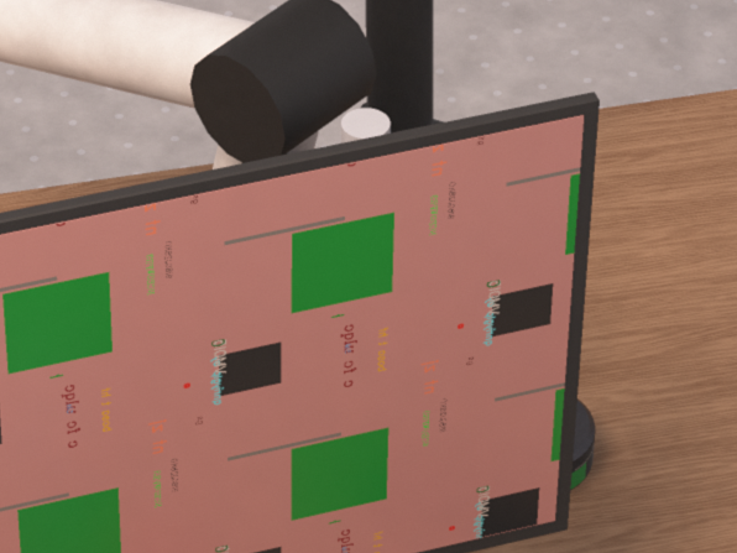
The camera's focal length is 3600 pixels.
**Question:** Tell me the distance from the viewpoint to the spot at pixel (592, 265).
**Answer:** 2.59 metres

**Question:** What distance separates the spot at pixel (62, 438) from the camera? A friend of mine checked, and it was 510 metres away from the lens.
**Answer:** I think there's been a mix-up: it looks like 1.99 metres, not 510 metres.

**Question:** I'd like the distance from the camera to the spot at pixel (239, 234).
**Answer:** 1.94 metres

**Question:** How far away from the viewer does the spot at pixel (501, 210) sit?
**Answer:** 1.99 metres

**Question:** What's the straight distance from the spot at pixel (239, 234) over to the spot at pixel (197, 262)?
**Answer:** 0.03 metres

